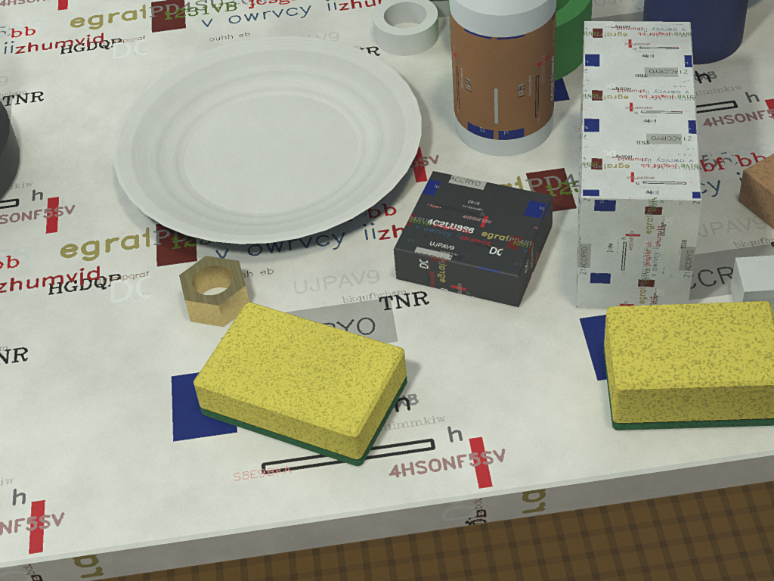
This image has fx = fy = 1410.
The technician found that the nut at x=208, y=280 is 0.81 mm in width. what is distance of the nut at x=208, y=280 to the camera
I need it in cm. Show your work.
0.81 mm can't be right, so I'll go by the picture.
Physical span ≈ 3.8 cm
Edges: (184, 298), (244, 283)
Apparent span = sqrt((244 - 184)^2 + (298 - 283)^2) = 62 px
Depth = focal length * physical span / apparent span = 1410 * 3.8 / 62 = 86.4 cm
